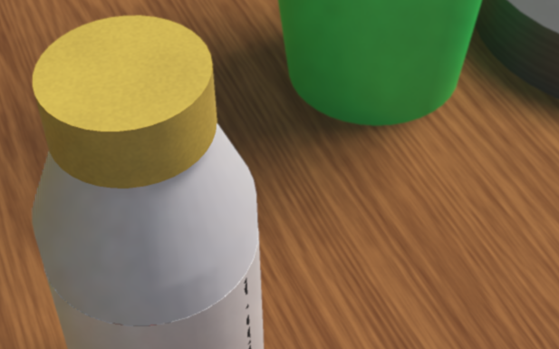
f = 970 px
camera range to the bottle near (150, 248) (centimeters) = 16.7
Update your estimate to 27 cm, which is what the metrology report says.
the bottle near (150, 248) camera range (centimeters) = 27
